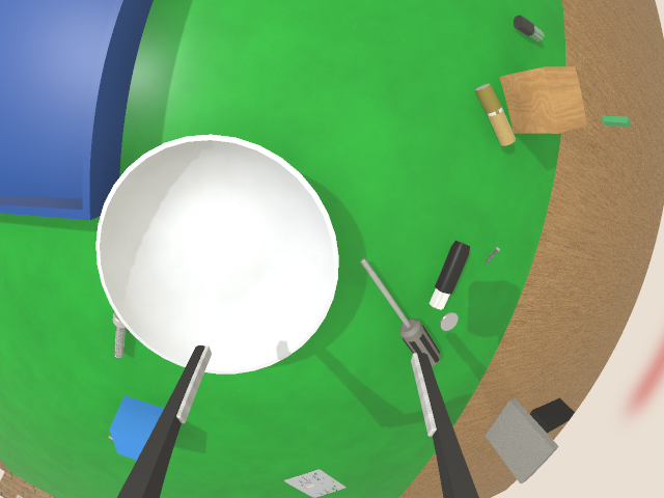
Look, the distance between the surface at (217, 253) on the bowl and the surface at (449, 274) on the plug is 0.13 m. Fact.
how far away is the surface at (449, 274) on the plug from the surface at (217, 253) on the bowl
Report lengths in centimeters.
13 cm
